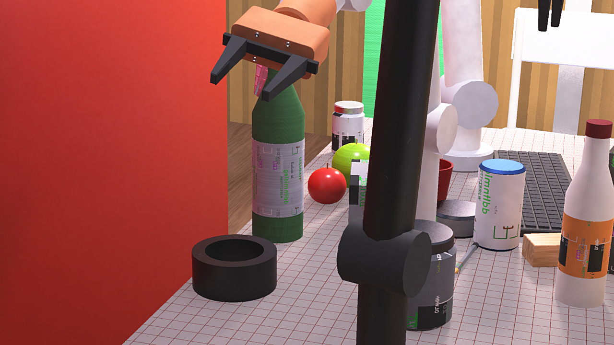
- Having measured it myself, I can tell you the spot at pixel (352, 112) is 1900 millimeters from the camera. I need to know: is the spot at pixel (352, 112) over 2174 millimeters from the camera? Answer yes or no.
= No.
